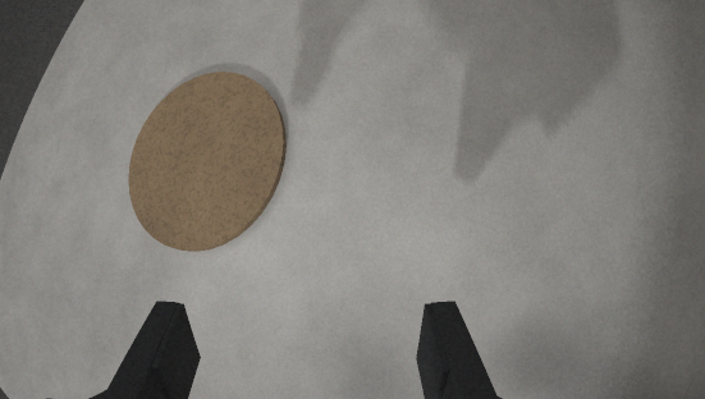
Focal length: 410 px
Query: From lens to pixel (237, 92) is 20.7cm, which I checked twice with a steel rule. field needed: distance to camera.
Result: 20.7cm
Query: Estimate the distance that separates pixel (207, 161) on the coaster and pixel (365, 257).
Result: 9.4cm
